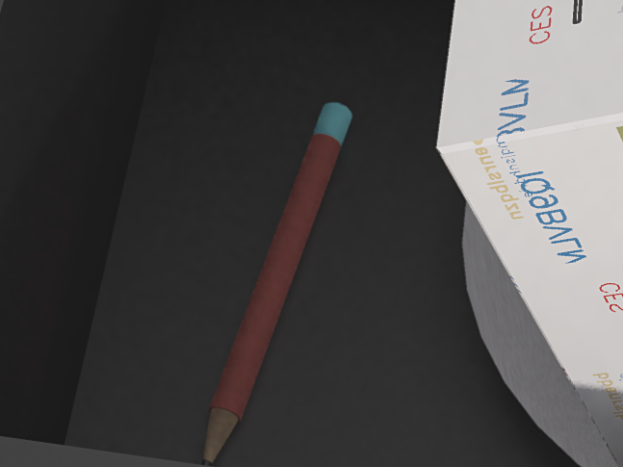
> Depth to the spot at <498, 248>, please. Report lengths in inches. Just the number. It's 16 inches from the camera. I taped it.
16
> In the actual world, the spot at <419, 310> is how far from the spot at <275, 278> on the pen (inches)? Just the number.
2.4
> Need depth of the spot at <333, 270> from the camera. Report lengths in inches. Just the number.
27.2
